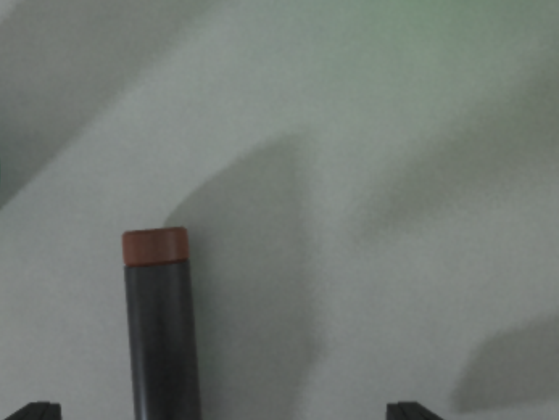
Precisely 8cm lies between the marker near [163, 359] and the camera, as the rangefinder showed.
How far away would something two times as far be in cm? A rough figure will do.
16cm
